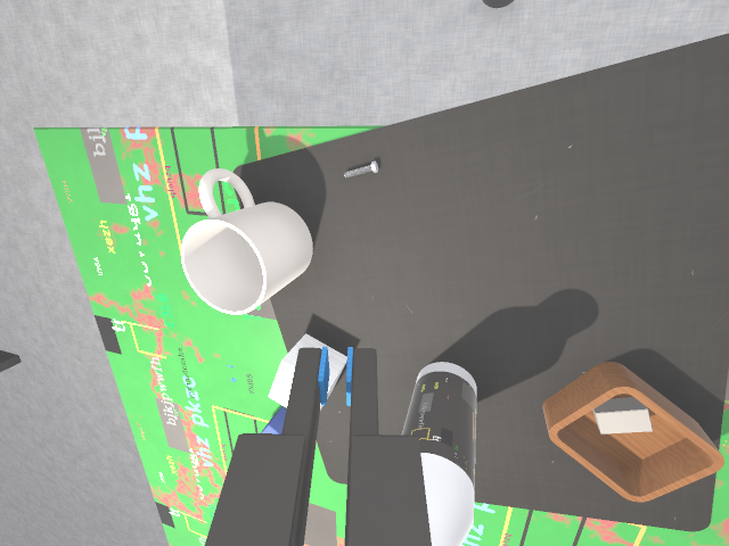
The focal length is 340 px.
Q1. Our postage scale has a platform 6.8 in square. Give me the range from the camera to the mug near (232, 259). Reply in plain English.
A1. The camera is 13.1 in from the mug near (232, 259).

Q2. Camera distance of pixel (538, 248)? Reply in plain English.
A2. About 10.5 in from the camera.

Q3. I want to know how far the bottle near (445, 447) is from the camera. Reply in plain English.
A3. The depth is 9.4 in.

